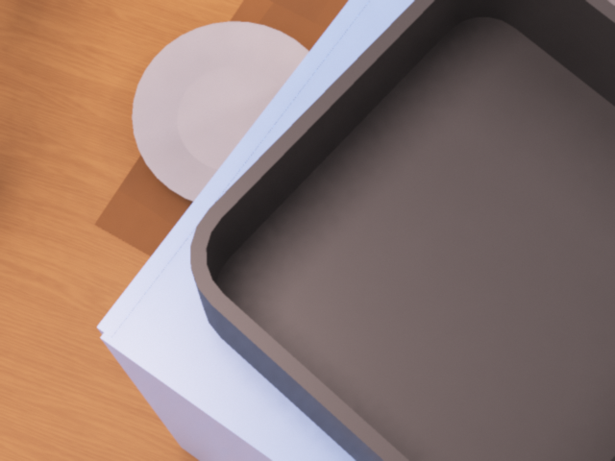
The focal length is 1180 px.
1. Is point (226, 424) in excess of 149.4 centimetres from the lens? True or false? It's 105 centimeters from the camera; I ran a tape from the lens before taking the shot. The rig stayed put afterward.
False.
